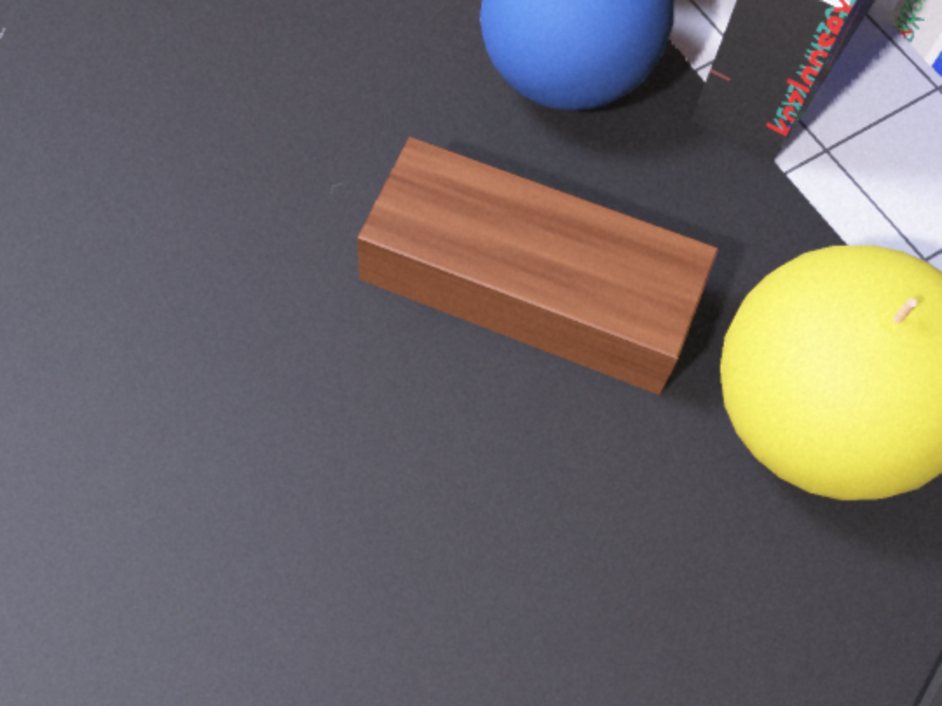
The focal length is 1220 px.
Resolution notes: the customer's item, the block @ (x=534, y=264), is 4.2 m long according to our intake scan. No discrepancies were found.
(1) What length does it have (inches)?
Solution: I think there's been a mix-up: it looks like 4.2 in, not 4.2 m.
